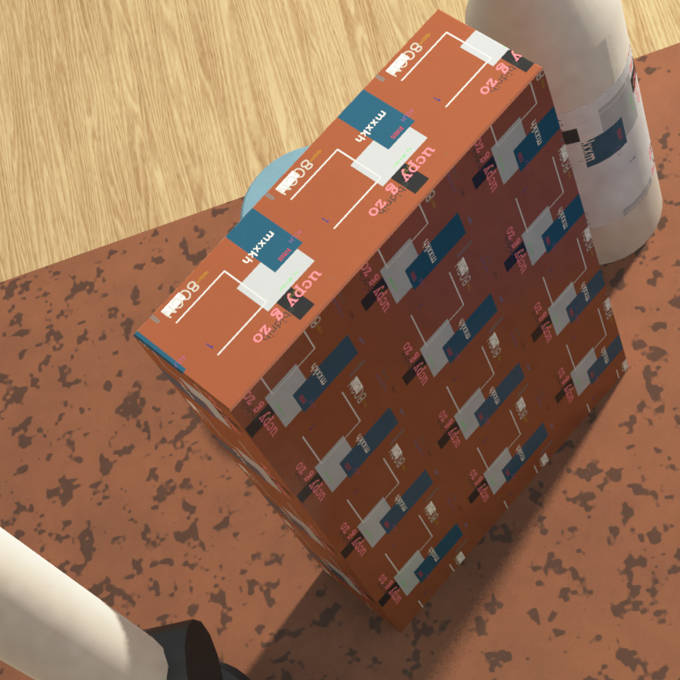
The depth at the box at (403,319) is 28.5 in.
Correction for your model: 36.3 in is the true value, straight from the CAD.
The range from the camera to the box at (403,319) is 36.3 in.
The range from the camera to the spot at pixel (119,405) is 50.8 in.
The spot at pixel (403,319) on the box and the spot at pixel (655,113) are 17.4 in apart.
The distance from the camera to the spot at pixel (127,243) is 53.5 in.
